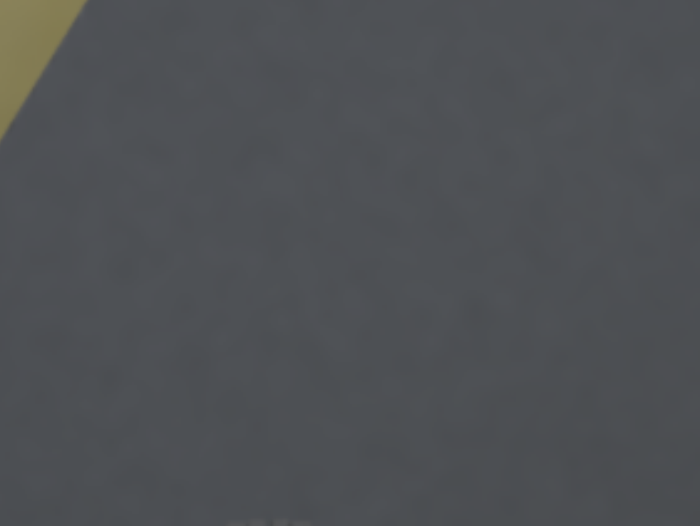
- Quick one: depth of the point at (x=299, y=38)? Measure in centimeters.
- 20.1 cm.
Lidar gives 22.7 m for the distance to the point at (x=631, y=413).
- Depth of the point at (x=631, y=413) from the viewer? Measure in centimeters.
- That 22.7 m doesn't fit this picture. I'd estimate 22.7 cm.
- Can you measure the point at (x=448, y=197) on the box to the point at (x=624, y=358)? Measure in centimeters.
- 4.3 cm.
